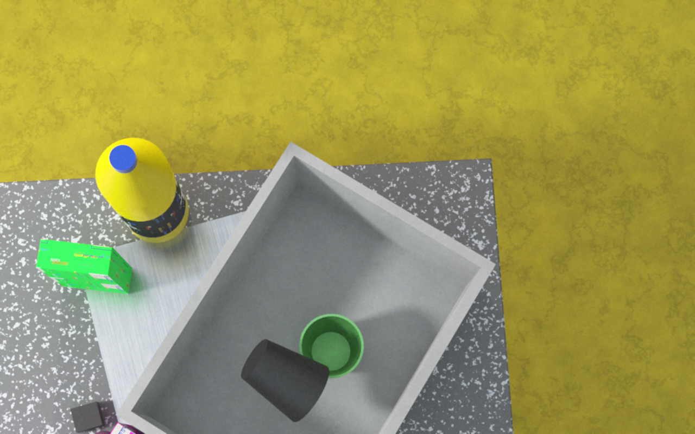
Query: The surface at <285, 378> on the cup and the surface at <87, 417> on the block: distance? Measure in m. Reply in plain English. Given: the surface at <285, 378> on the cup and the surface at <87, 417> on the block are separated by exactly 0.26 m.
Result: 0.26 m
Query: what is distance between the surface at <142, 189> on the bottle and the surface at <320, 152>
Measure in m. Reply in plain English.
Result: It comes to 0.96 m.
